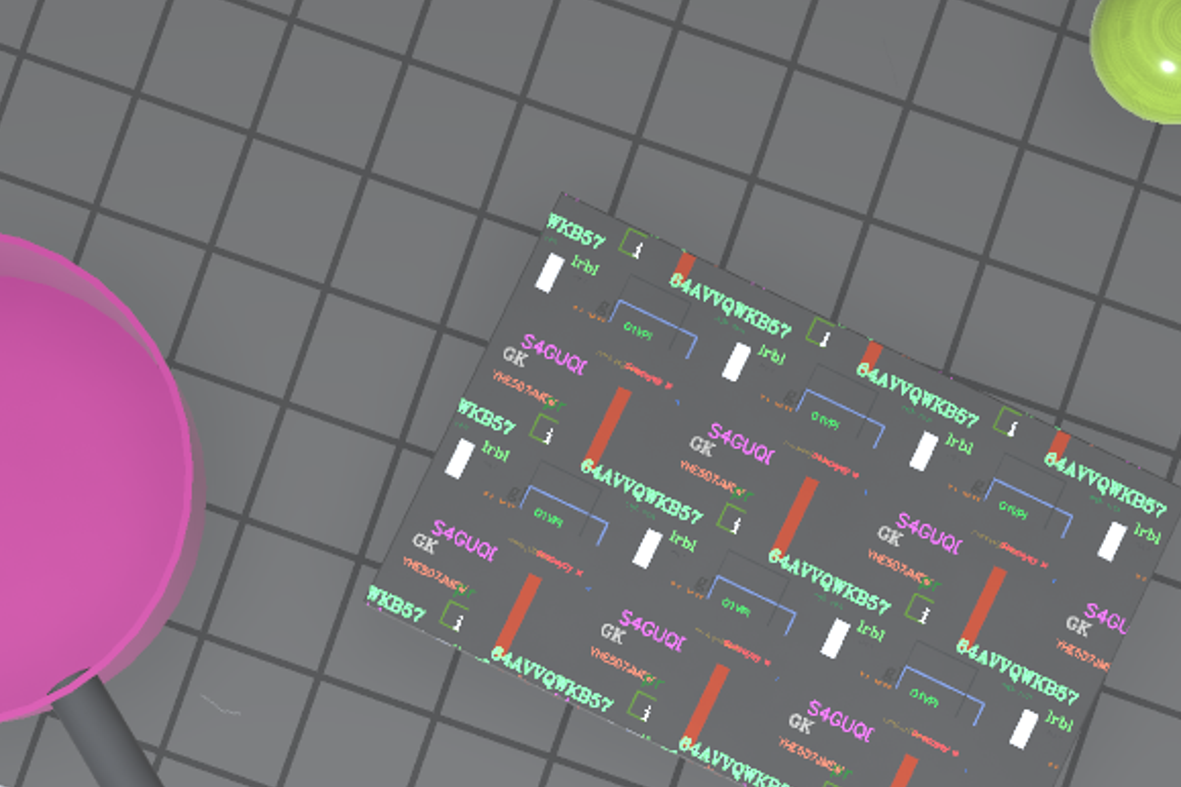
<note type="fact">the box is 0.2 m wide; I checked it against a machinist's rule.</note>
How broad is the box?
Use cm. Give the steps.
Physical span = 20.0 cm (your figure)
No estimate is needed, so the answer is 20.0 cm.
